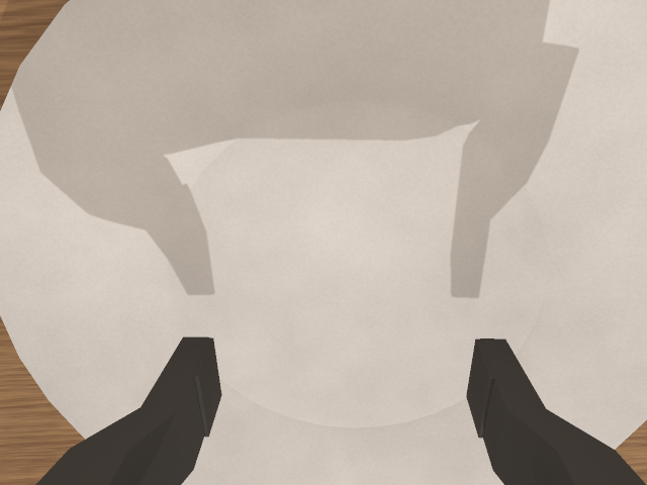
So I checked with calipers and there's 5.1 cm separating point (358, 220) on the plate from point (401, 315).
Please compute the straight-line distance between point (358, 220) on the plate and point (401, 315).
5.1 cm.
